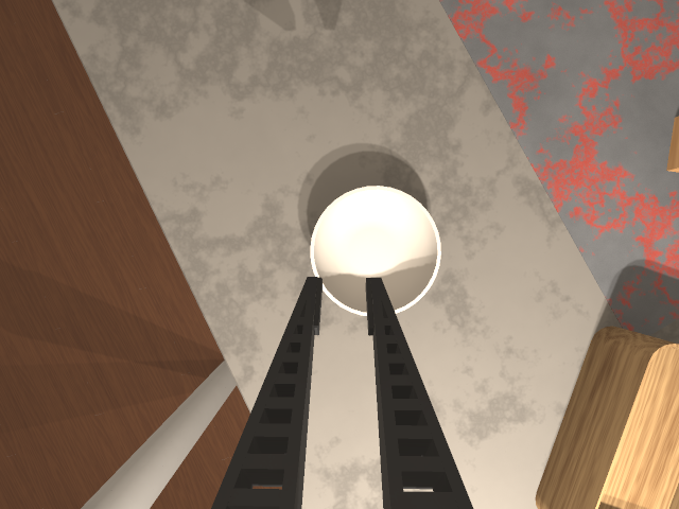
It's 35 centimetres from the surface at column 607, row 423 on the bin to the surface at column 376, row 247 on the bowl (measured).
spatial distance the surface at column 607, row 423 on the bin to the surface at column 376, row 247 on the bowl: 35 centimetres
